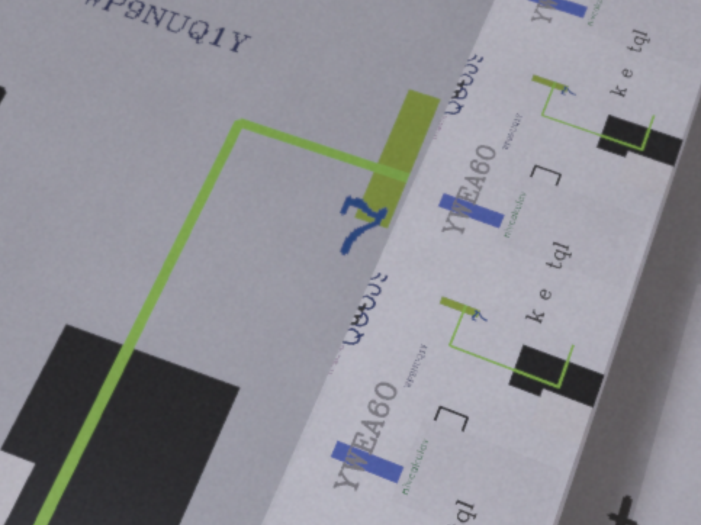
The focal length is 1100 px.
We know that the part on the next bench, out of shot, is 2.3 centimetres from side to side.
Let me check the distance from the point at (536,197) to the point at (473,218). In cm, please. 1.2 centimetres
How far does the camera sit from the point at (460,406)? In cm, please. 18.7 centimetres
